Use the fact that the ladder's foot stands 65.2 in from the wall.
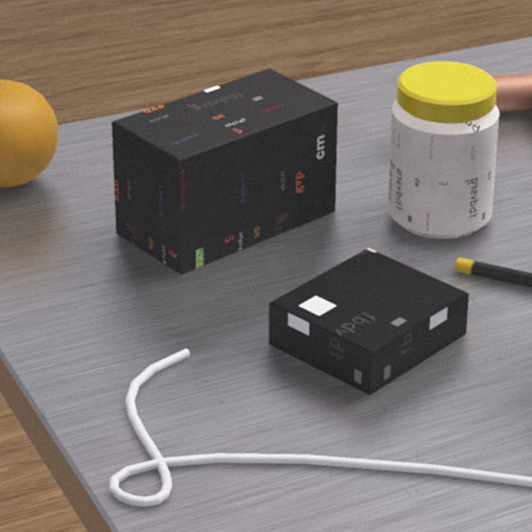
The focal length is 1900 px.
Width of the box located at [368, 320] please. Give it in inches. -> 3.4 in
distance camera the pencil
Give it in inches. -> 43.9 in
